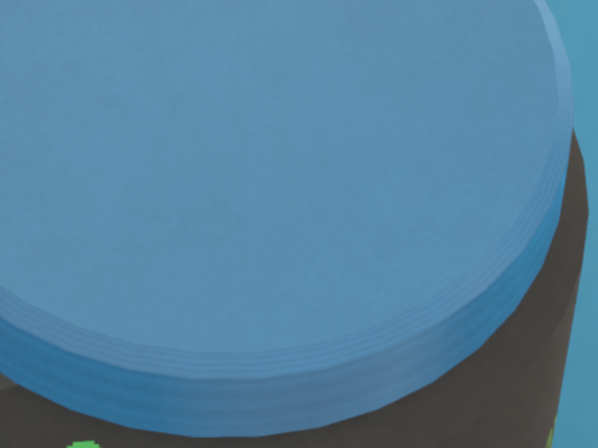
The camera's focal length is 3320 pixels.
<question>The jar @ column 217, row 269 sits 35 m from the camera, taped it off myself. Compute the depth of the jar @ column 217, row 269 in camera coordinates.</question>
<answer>About 35.1 centimetres, going by the photo. Is 35 m a typo?</answer>
